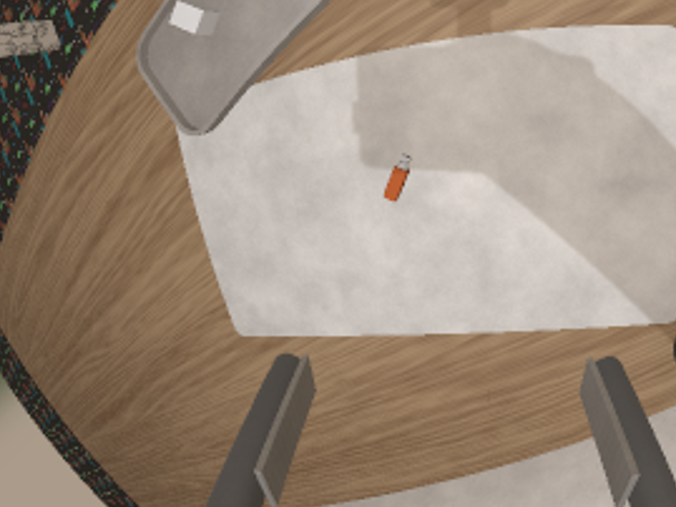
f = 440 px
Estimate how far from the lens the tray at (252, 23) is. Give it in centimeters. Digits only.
40.1
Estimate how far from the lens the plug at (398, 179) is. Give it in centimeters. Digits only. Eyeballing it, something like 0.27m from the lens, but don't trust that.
39
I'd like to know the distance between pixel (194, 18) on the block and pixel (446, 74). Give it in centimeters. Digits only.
26
